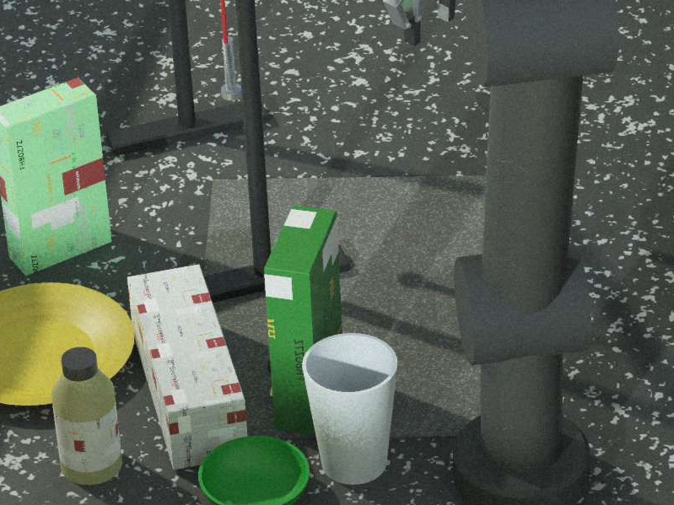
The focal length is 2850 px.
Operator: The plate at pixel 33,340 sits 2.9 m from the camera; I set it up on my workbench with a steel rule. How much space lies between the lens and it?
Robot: 2.9 m
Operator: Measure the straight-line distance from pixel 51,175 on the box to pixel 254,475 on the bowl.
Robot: 0.4 m
